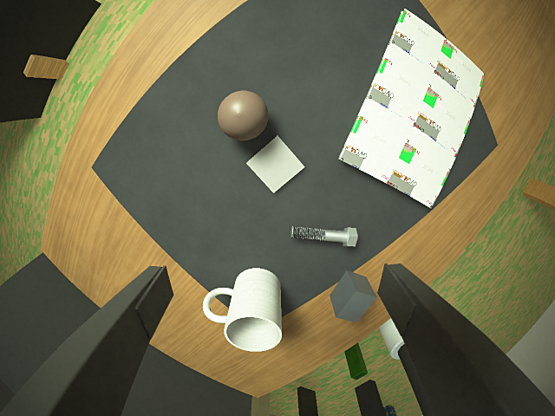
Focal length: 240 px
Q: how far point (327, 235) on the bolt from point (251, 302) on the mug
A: 13 cm
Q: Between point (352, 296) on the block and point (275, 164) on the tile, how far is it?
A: About 20.6 cm, straight-line.
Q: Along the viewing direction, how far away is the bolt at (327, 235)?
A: Depth: 31.1 cm.
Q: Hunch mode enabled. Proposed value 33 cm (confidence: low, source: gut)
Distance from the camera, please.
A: Roughly 31.1 cm.
